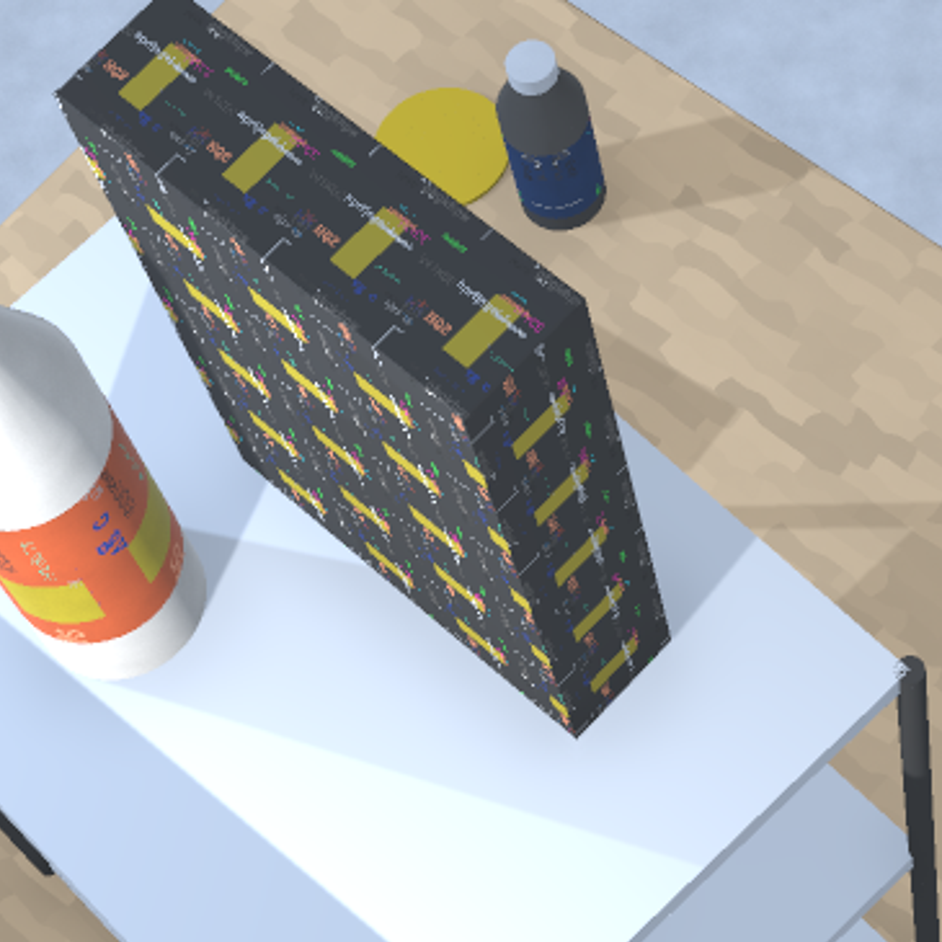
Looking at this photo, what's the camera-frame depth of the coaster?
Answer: Depth: 188.1 cm.
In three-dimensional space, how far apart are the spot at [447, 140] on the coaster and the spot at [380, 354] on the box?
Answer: 94.5 cm
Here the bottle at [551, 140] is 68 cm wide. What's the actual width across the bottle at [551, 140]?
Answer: That 68 cm doesn't fit this picture. I'd estimate 5.3 cm.
